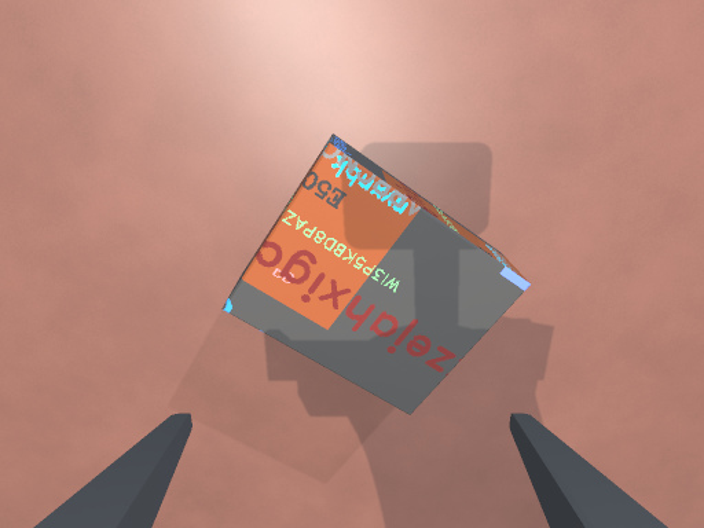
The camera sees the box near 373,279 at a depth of 0.16 m.
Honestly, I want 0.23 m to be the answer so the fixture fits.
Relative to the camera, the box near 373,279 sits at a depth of 0.16 m.
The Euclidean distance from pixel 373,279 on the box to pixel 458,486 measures 0.16 m.
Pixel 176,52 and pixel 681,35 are 0.19 m apart.
